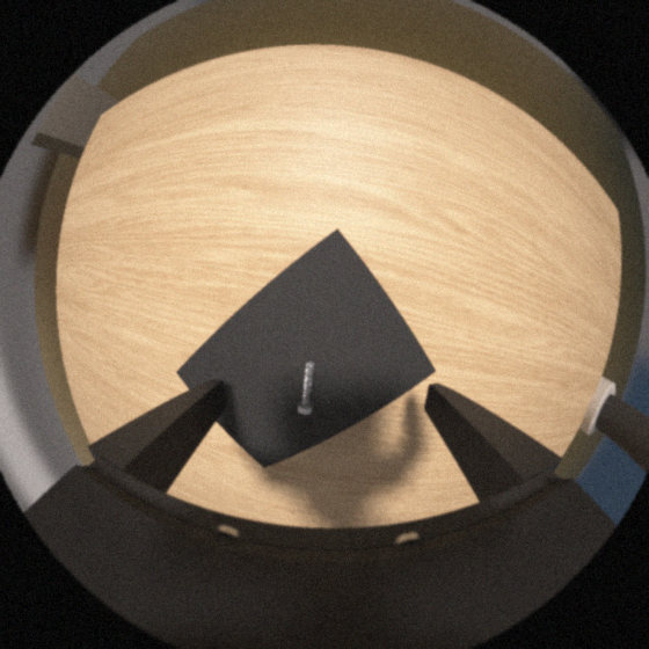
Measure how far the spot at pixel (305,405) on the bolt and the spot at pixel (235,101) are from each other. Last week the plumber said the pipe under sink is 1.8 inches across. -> 9.3 inches
